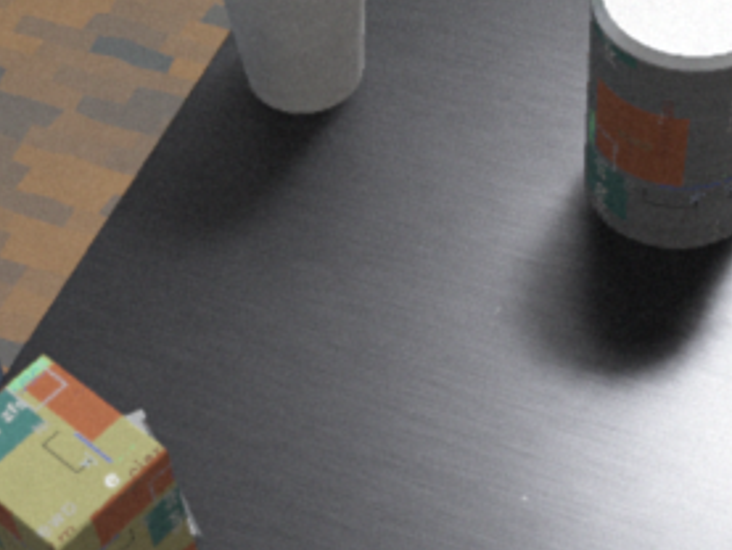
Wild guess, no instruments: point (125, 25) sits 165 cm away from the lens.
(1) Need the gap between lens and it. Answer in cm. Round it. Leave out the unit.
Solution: 211
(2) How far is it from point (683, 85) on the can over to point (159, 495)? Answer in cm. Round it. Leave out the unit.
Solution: 27
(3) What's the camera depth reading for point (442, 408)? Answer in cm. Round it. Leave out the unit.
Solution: 69
